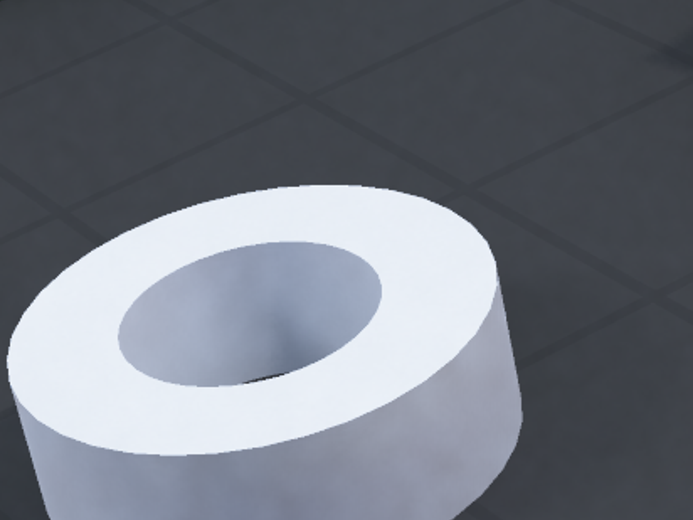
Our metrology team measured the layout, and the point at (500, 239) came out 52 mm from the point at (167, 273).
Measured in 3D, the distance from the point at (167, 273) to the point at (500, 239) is 52 mm.
